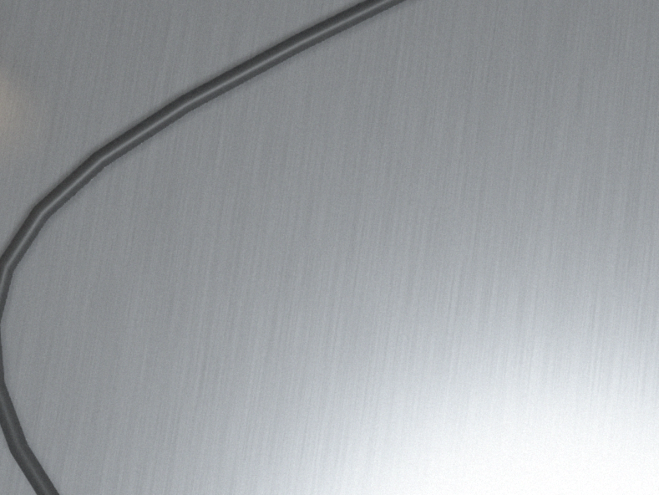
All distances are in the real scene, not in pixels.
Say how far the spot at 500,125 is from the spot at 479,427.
3.5 in.

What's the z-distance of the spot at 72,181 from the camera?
16.8 in.

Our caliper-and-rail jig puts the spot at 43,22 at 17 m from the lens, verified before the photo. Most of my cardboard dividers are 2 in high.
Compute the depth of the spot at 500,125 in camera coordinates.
17.2 in.

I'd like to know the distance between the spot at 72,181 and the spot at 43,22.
2 in.

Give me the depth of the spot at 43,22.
It looks closer to 17.3 in, so I'd double-check that 17 m.

